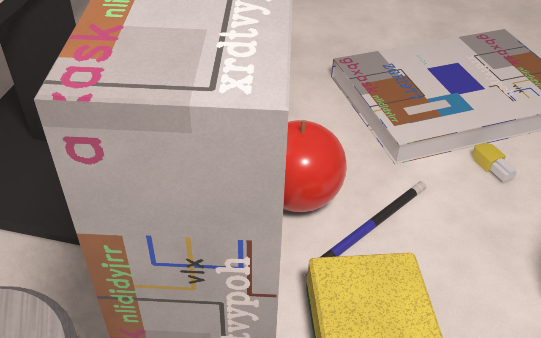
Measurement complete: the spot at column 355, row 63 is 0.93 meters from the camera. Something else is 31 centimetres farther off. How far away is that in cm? 124 centimetres.
